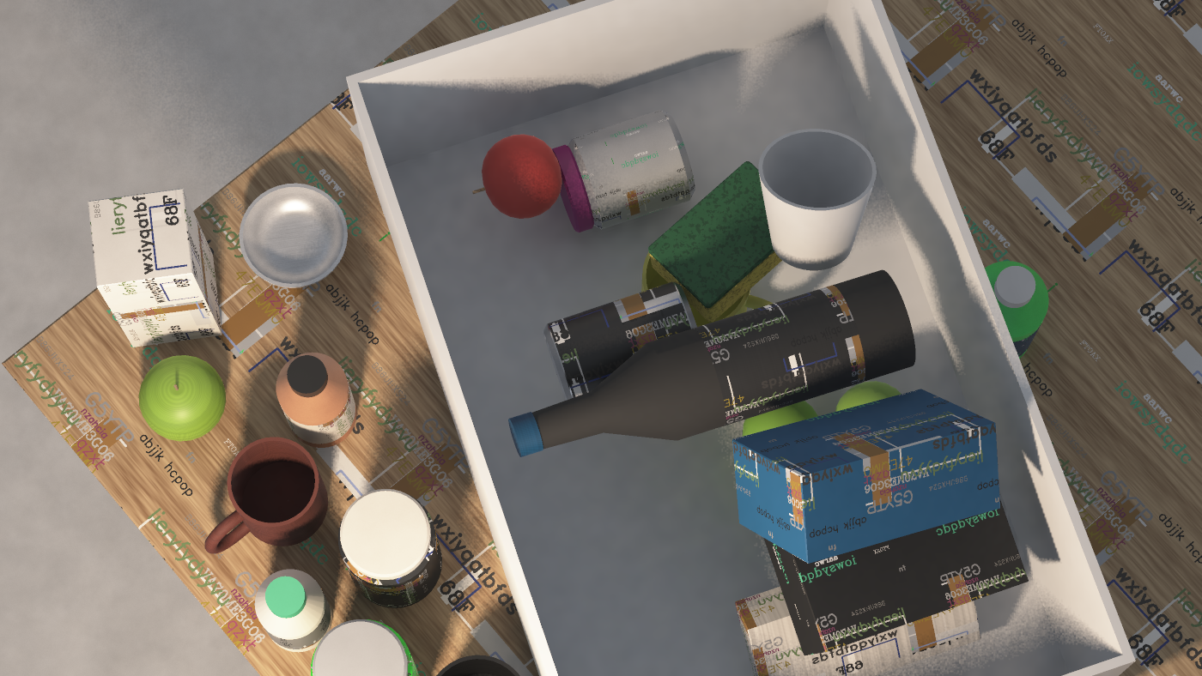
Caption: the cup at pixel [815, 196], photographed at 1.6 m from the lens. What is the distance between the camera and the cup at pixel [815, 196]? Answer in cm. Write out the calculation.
Distance from the camera = 160.0 cm (from the question)
There's nothing to calculate: the depth is 160.0 cm.
